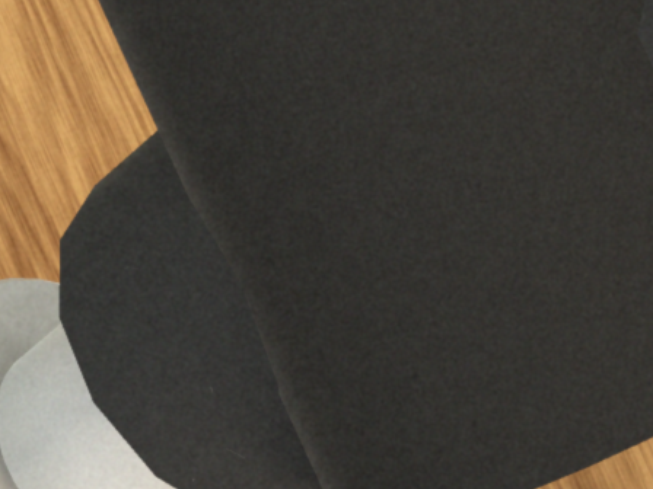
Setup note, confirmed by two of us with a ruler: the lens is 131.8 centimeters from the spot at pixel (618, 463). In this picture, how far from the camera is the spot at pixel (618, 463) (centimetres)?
That's given as 131.8 centimeters.
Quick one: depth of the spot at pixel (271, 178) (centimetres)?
It's 68.1 centimeters away.
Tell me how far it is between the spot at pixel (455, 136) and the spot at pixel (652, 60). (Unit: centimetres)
Straight line: 4.1 centimeters.
